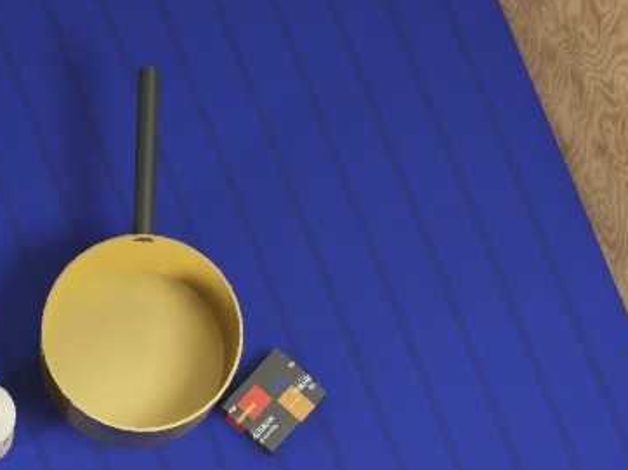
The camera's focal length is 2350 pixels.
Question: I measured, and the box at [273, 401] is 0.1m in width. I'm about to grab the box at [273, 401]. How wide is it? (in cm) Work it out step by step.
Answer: Real size = 10.0 cm (as stated)
There's nothing to calculate: the width is 10.0 cm.
